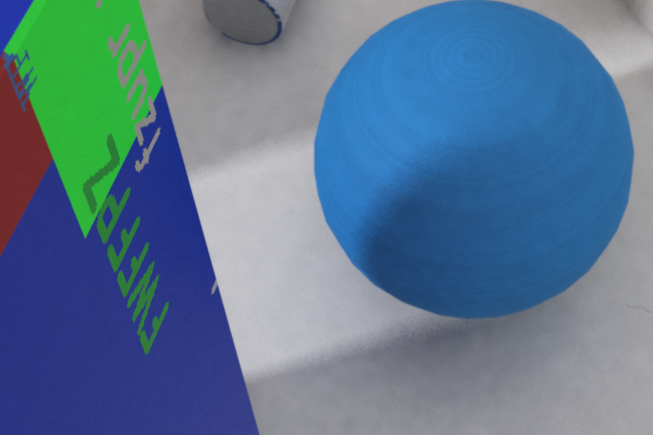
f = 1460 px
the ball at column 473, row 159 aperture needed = 0.064 meters
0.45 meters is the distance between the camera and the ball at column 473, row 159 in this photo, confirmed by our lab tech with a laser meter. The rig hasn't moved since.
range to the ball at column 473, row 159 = 0.45 meters
